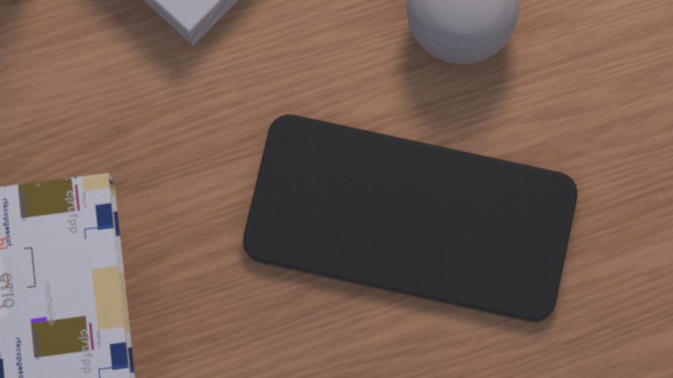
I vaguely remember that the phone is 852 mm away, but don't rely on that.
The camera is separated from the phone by 956 mm.
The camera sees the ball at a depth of 930 mm.
